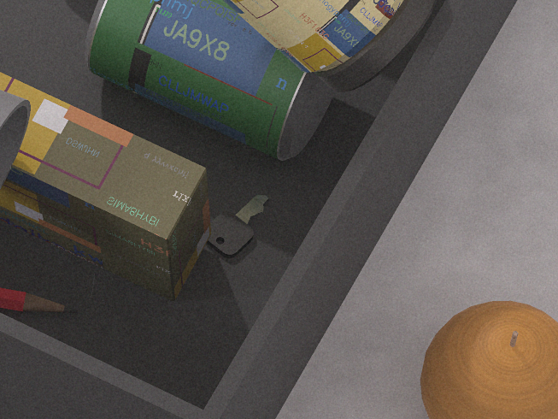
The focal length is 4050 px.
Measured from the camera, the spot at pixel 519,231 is 1.94 m away.
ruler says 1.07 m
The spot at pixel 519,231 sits 1.07 m from the camera.
